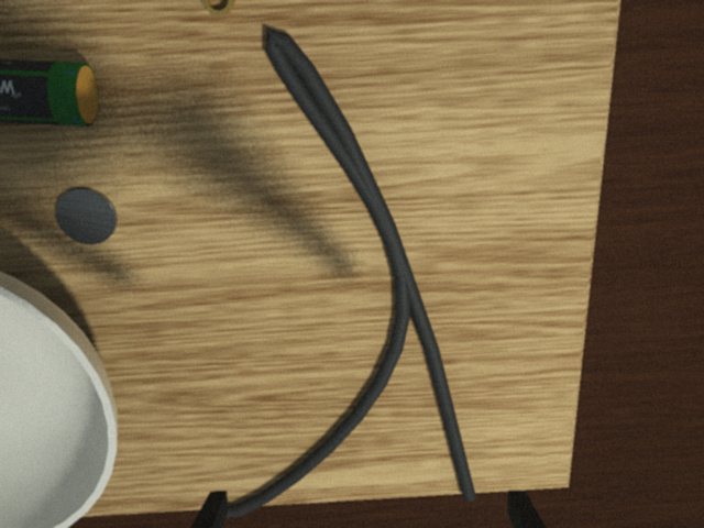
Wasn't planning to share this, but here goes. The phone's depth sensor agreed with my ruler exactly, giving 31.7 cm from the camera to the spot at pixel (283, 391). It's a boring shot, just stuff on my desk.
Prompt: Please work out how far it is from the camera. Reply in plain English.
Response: 31.7 cm, as you mentioned.

